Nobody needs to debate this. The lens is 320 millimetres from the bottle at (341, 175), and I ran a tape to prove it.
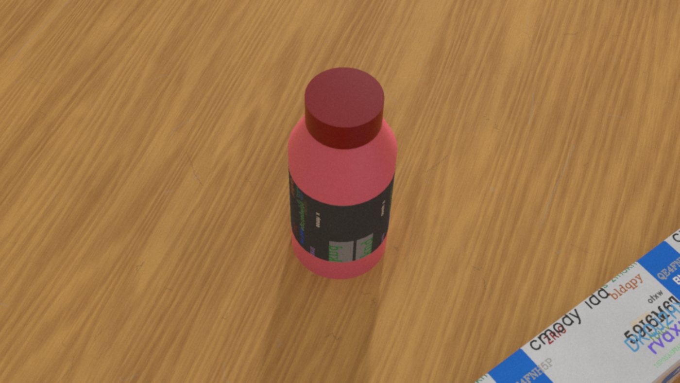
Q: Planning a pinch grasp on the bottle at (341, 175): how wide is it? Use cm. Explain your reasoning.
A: Distance = 32.0 cm, as given
Endpoints: (288, 173), (394, 173)
Size in the image = 394 − 288 = 106 px
Focal length ≈ 880 px
Real size = distance × size in the image ÷ focal length = 32.0 × 106 ÷ 880 = 3.9 cm
